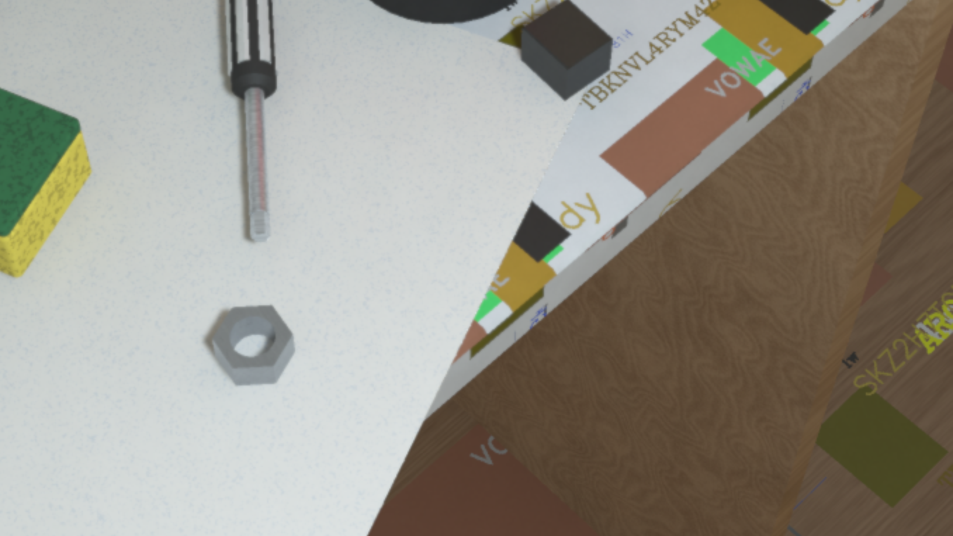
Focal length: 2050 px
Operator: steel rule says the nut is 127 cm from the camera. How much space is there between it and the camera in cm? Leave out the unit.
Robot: 127
